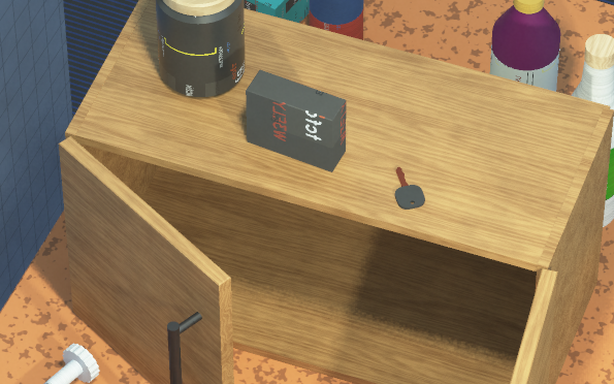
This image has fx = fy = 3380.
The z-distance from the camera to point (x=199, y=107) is 3.08 m.
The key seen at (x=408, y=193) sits 3.01 m from the camera.
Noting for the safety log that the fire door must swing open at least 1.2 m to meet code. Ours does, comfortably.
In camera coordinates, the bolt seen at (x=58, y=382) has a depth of 3.16 m.
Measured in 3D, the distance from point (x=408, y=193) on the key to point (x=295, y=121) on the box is 0.12 m.
